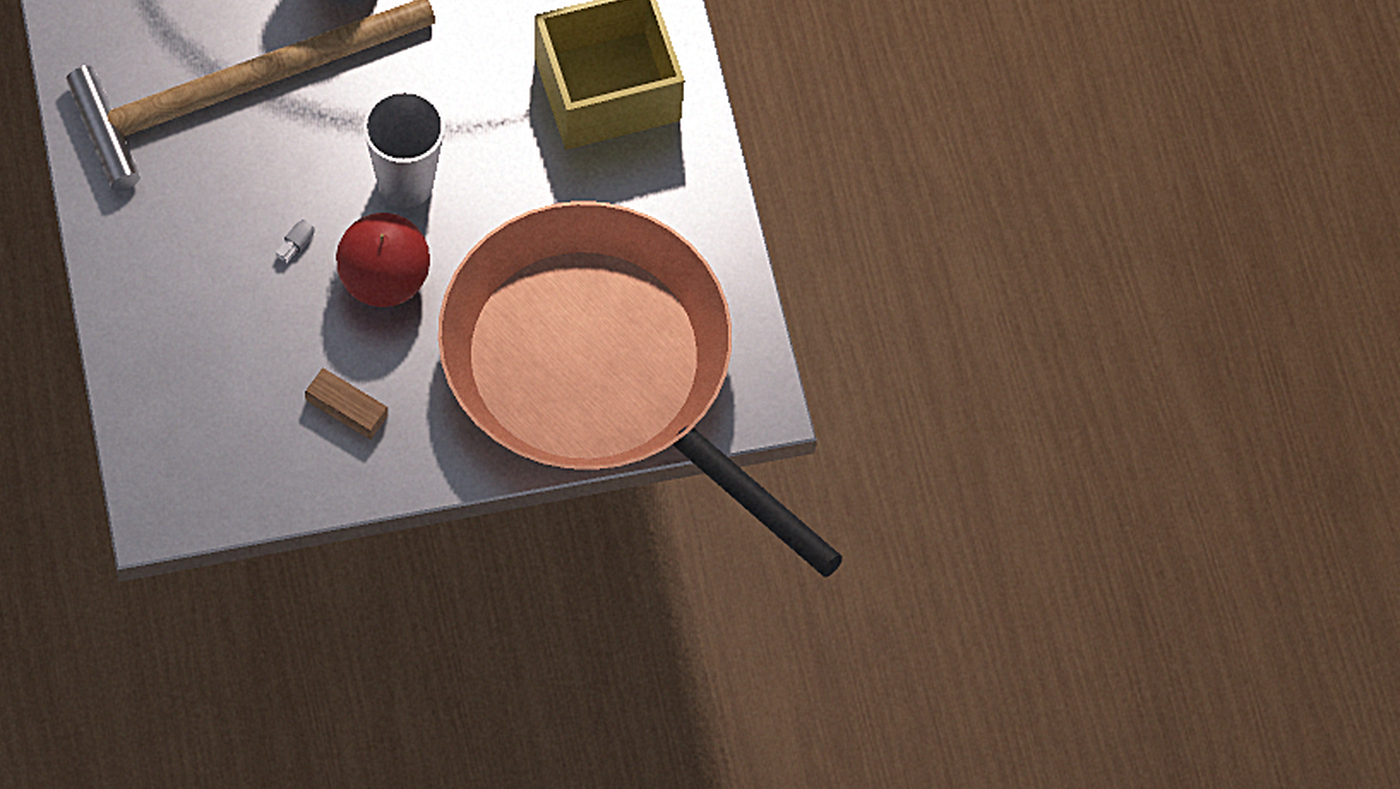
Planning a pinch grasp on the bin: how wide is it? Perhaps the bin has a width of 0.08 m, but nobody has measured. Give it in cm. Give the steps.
Distance ≈ 364.8 cm
Endpoints: (543, 84), (674, 50)
Size in the image = √((674 − 543)² + (84 − 50)²) = 135 px
Focal length ≈ 4350 px
Physical size = distance × size in the image ÷ focal length = 364.8 × 135 ÷ 4350 = 11.3 cm
